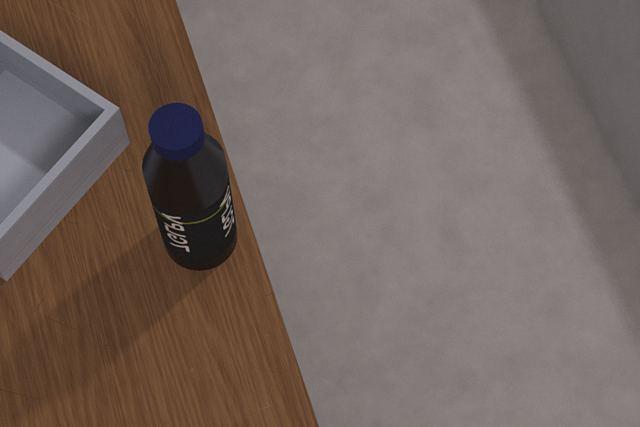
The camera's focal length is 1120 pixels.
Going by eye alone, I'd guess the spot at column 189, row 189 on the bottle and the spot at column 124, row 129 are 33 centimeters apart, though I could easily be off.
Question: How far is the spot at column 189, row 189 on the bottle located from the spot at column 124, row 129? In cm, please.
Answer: Estimated: 14 centimeters.

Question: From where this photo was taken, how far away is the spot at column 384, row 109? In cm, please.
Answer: It's about 181 centimeters away.

